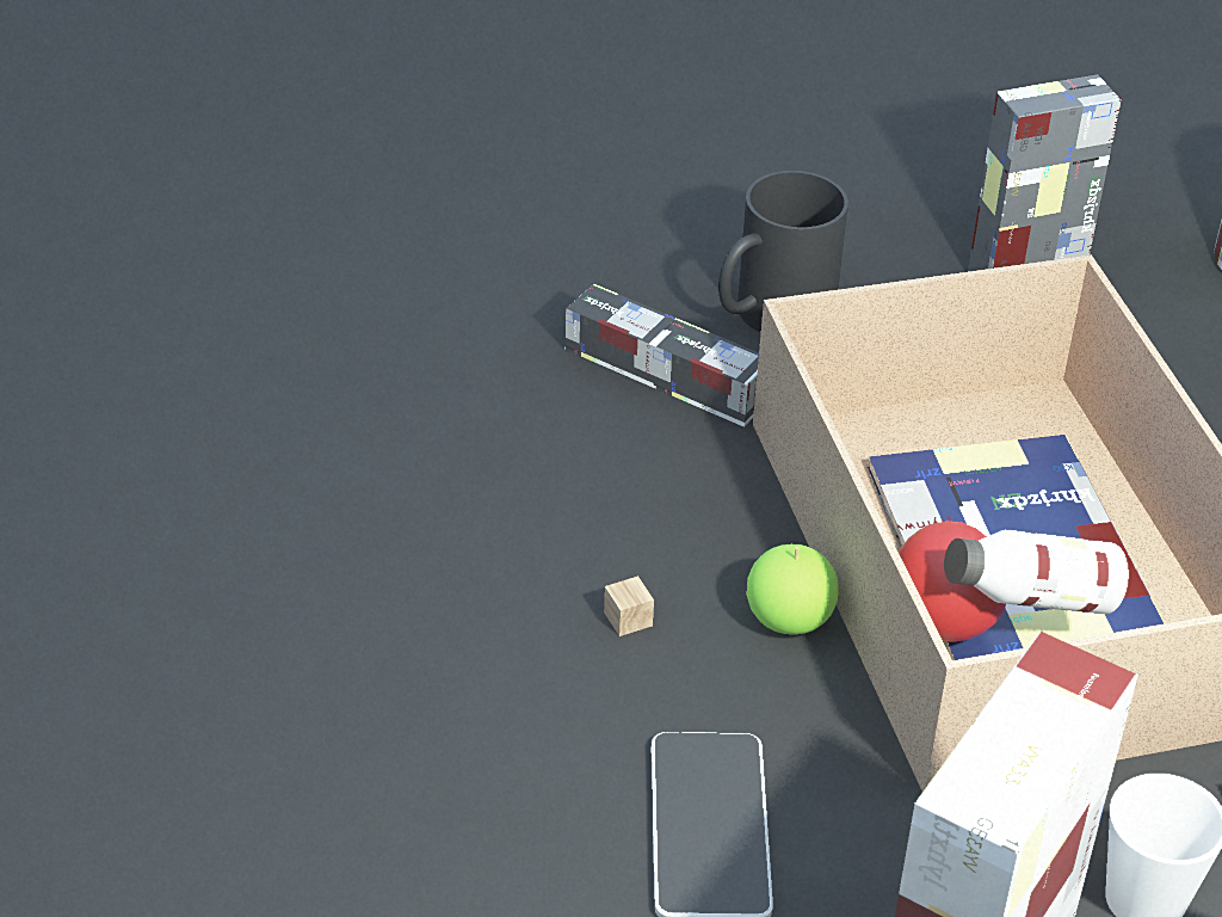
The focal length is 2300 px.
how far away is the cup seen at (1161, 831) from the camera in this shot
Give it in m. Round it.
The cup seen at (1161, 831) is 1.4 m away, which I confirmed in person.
1.4 m
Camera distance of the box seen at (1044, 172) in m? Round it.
1.8 m
